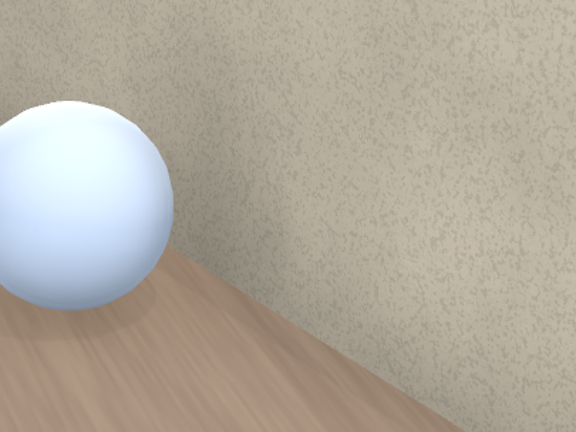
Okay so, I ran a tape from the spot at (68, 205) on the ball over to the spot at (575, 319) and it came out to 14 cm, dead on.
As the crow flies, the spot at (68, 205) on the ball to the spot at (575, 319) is 14 cm.
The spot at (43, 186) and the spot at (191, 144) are 7 cm apart.
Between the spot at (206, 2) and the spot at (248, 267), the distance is 8 cm.
